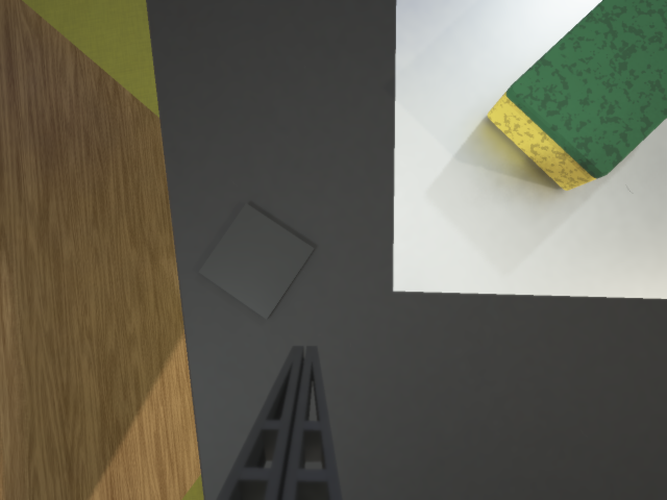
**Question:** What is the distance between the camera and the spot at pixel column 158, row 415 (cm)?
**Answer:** 55.9

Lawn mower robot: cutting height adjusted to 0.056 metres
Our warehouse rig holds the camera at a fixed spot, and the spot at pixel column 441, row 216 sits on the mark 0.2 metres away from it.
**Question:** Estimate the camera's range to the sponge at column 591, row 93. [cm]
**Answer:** 17.1

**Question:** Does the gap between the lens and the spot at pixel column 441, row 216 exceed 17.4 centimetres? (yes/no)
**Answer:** yes

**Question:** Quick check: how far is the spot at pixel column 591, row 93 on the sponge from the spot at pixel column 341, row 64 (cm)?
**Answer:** 14.1

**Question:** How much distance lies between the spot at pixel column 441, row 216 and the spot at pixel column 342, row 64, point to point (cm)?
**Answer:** 11.7

